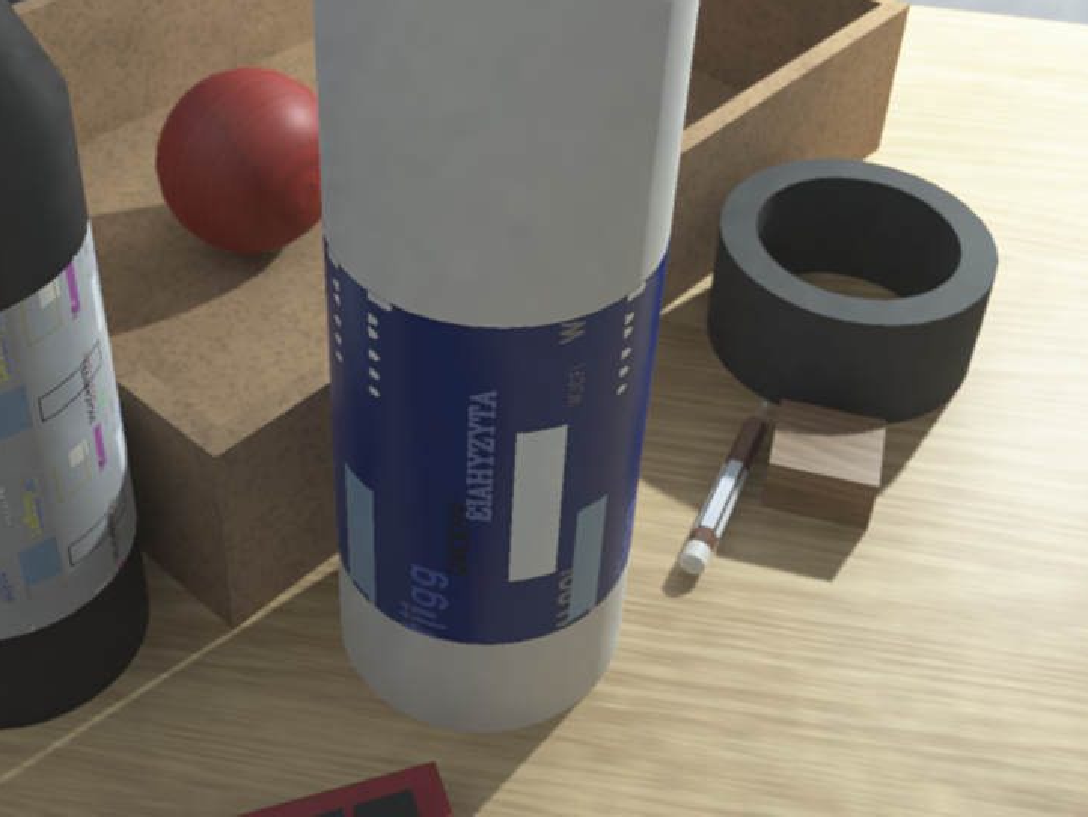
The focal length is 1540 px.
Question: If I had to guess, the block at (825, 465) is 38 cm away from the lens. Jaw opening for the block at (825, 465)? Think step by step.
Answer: Depth ≈ 51.3 cm
Opposite edges: (770, 453), (879, 475)
Apparent size = √((879 − 770)² + (475 − 453)²) = 111 px
Real size = depth × apparent size ÷ focal length = 51.3 × 111 ÷ 1540 = 3.7 cm
